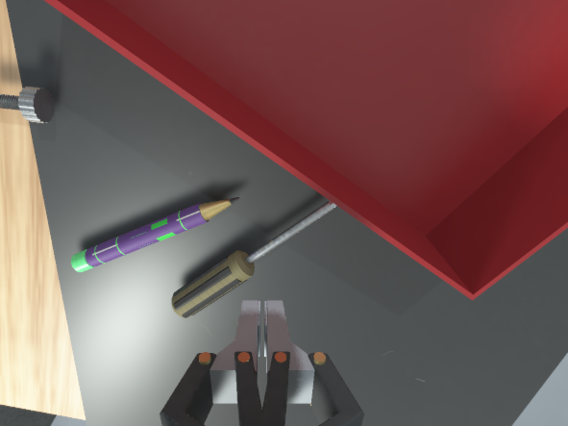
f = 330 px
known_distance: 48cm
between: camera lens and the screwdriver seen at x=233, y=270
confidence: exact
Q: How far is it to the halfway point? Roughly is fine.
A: That comes to 24cm.
